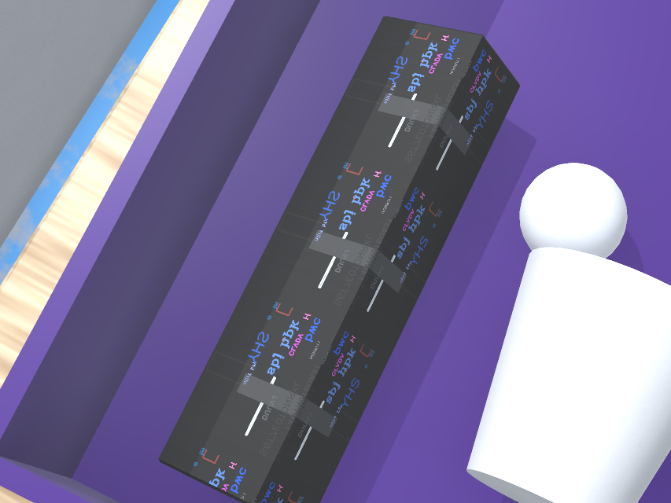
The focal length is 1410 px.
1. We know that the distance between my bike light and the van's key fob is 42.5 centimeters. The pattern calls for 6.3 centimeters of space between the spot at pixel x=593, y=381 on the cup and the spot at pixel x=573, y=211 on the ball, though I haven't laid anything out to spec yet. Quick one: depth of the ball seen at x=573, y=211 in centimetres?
That's 50.5 centimeters.
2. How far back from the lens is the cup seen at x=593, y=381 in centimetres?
Its depth is about 45.8 centimeters.
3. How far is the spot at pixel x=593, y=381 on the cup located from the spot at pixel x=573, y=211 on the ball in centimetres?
Estimated: 7.4 centimeters.
